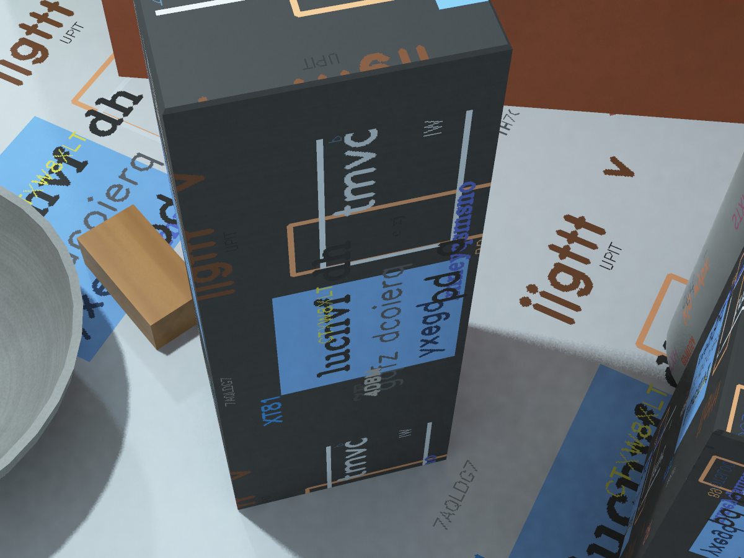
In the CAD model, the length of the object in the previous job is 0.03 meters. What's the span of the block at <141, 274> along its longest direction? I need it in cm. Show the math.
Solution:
Depth ≈ 42.5 cm
Edges: (101, 223), (189, 328)
Apparent span = sqrt((189 - 101)^2 + (328 - 223)^2) = 137 px
Focal length ≈ 1210 px
Actual span = depth * apparent span / focal length = 42.5 * 137 / 1210 = 4.8 cm
